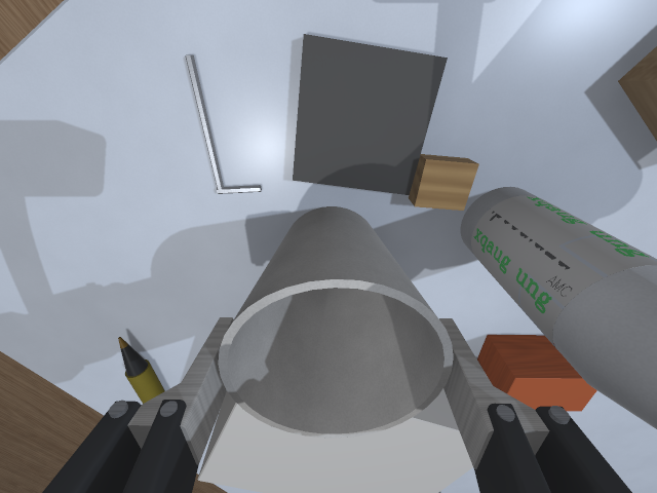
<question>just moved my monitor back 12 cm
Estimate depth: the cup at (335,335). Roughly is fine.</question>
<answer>16 cm</answer>
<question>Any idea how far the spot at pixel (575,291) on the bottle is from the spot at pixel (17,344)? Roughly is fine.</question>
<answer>34 cm</answer>
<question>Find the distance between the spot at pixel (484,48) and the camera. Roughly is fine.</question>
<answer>13 cm</answer>
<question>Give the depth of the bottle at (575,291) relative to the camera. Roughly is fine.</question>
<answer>10 cm</answer>
